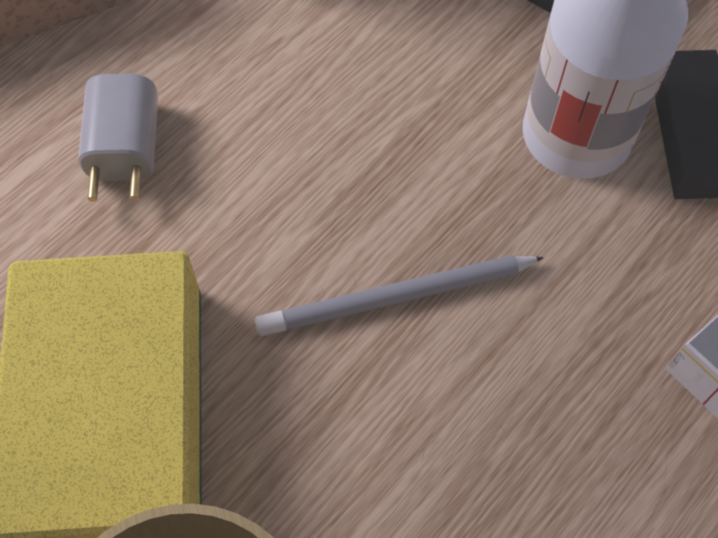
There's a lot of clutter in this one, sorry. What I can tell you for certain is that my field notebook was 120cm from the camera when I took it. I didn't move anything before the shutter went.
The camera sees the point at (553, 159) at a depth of 48cm.
